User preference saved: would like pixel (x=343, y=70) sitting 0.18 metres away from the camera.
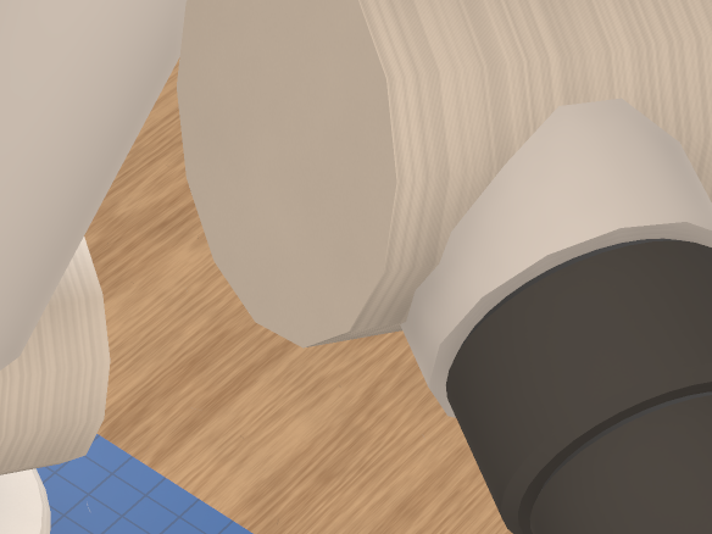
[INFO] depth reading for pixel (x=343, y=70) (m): 0.721
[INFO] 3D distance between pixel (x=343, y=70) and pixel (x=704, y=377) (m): 0.11
